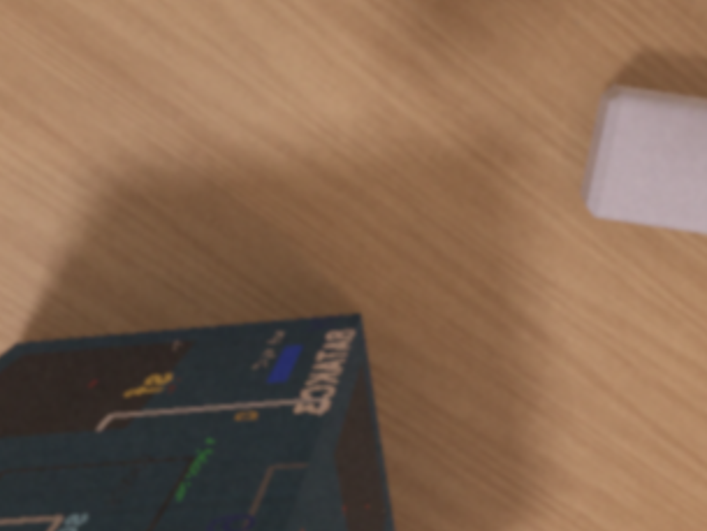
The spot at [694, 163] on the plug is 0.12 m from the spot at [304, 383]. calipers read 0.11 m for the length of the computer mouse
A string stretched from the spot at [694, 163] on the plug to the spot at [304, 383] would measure 0.12 m.
